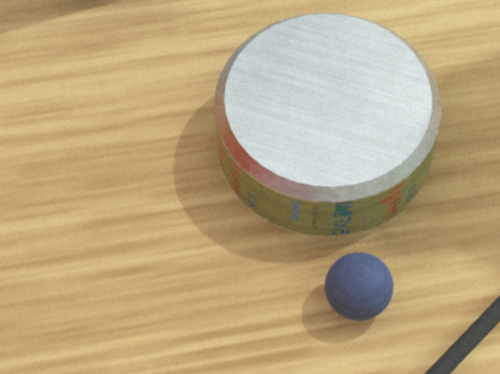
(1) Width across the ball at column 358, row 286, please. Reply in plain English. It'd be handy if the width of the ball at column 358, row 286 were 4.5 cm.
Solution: My estimate is 2.4 cm.
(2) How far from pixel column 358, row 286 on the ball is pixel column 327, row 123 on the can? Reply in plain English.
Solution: 6.3 cm
